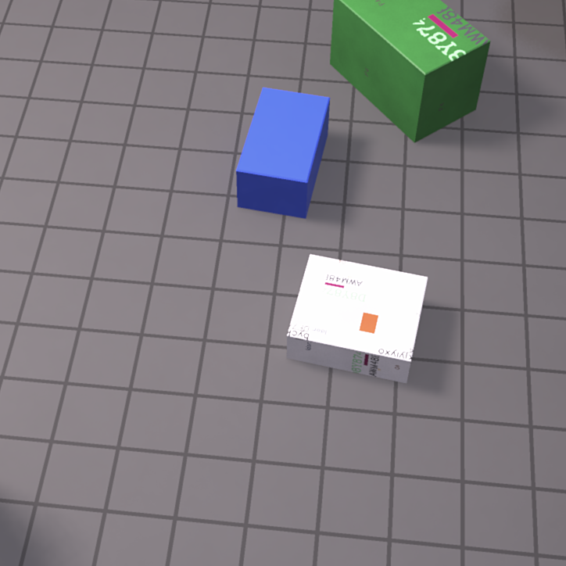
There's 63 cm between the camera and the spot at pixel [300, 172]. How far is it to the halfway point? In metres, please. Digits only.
0.315
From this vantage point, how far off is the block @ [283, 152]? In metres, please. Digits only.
0.639
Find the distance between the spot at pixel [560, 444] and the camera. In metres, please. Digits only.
0.567
